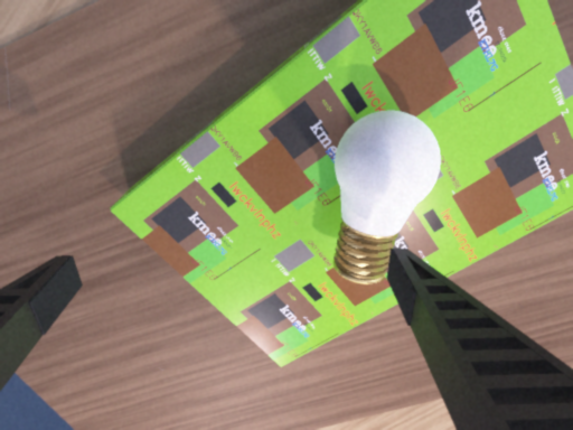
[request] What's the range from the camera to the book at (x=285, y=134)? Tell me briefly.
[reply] Around 165 millimeters.
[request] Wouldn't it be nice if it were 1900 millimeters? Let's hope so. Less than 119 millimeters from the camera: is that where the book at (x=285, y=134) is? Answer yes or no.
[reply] no
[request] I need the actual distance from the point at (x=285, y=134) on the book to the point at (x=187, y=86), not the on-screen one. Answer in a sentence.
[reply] My estimate is 57 millimeters.
